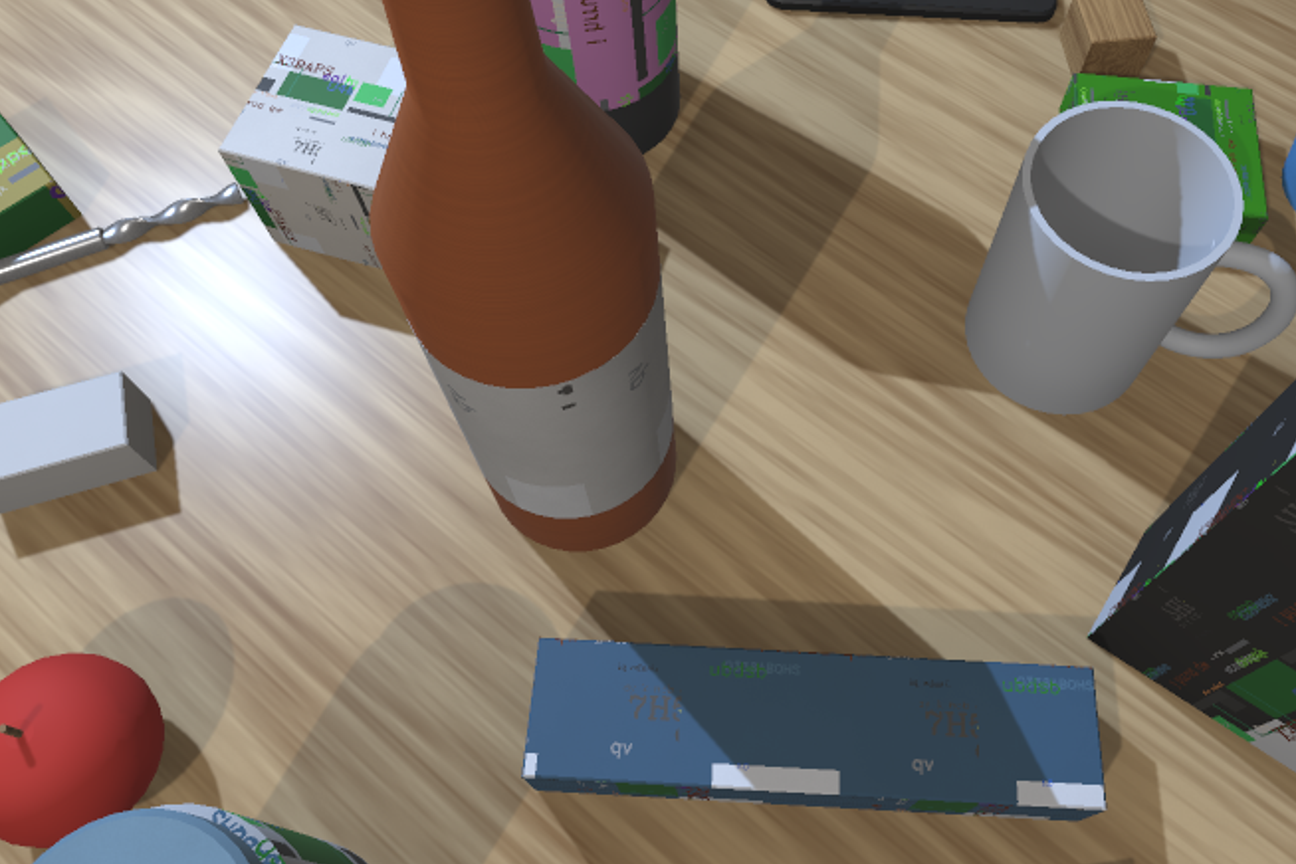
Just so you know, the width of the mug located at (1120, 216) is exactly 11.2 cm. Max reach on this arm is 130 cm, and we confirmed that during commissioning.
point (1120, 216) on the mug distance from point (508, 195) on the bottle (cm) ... 29.7
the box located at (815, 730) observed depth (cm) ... 39.5
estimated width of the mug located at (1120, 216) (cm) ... 11.2
